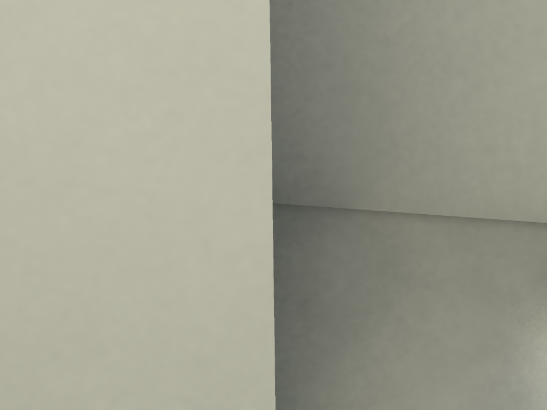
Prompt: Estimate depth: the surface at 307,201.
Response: Estimated at 0.893 metres.

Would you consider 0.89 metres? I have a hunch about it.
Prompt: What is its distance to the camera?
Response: Around 0.893 metres.

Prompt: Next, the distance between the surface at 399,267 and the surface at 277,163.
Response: My estimate is 0.135 metres.

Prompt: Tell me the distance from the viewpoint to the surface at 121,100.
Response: Maybe 0.376 metres.

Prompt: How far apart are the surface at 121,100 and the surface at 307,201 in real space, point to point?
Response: Roughly 0.525 metres in a straight line.

